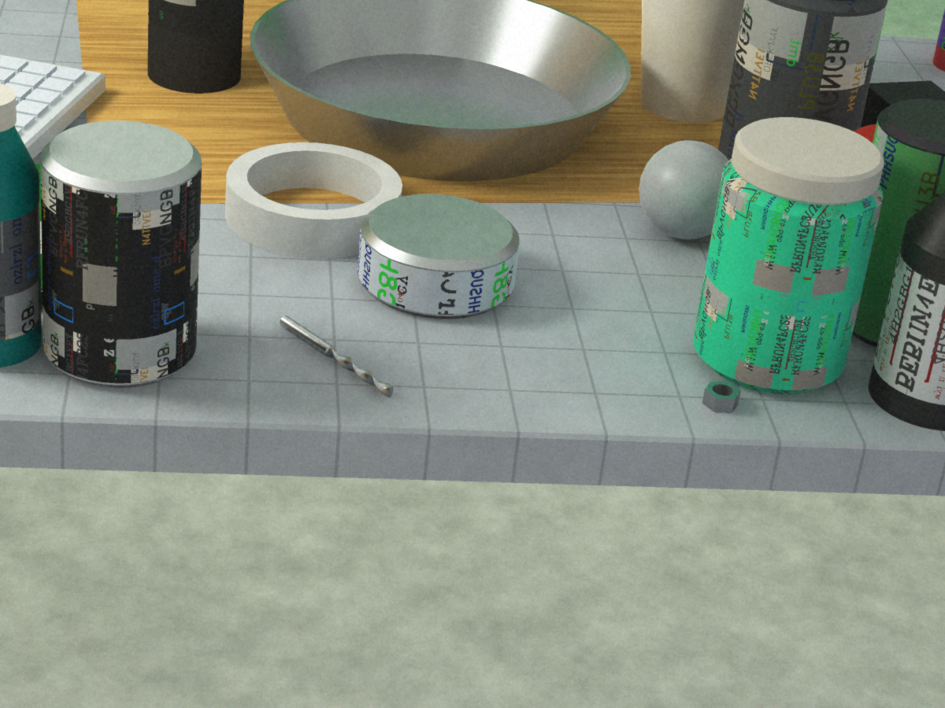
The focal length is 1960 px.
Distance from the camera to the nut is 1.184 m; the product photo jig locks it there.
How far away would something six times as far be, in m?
It works out to 7.104 m.

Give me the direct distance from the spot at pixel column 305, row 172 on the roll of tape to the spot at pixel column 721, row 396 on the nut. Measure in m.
0.373 m

